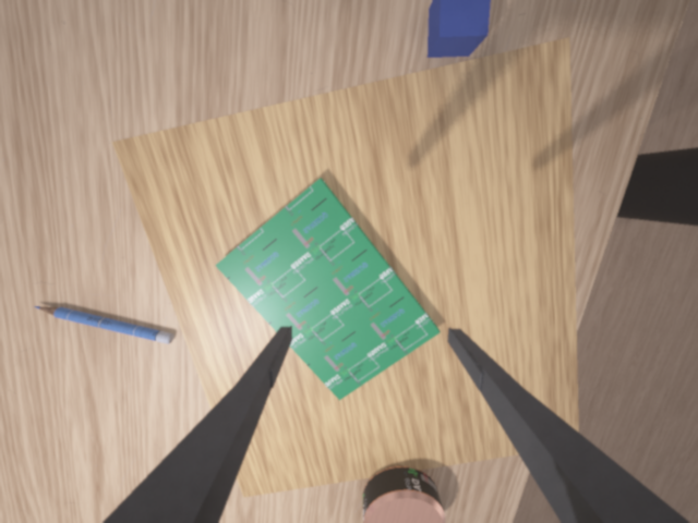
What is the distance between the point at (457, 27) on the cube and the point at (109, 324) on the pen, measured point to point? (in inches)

14.9 inches

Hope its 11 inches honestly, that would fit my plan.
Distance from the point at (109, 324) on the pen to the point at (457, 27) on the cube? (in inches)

14.9 inches

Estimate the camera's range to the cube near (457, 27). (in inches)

7.8 inches

